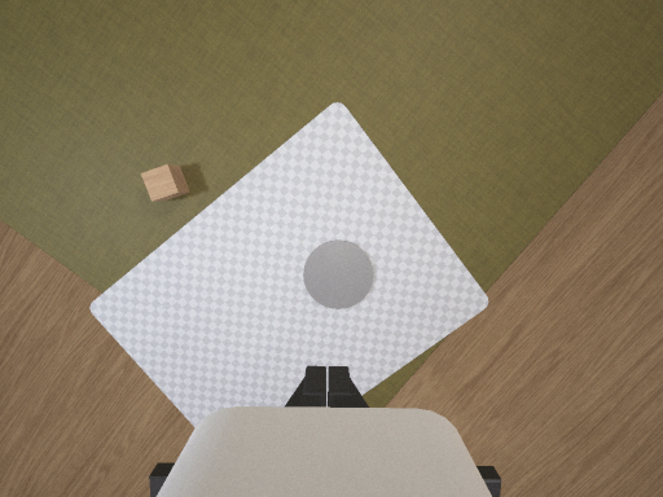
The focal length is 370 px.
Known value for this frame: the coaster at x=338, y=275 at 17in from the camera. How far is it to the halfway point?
8.5in
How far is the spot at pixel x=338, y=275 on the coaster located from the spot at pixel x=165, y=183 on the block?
8.5in
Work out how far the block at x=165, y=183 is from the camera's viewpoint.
15.5in
